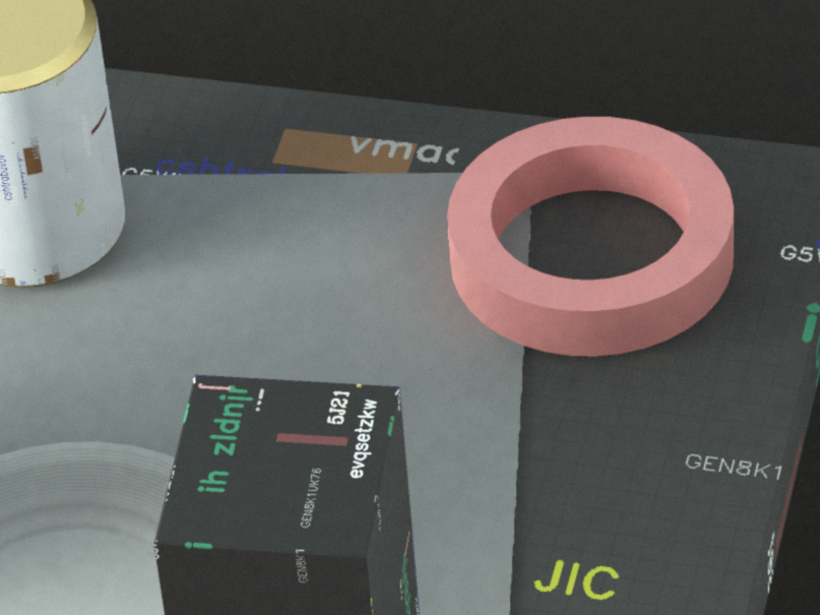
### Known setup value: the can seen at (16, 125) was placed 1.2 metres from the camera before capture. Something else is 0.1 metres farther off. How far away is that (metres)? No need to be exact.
1.3 metres

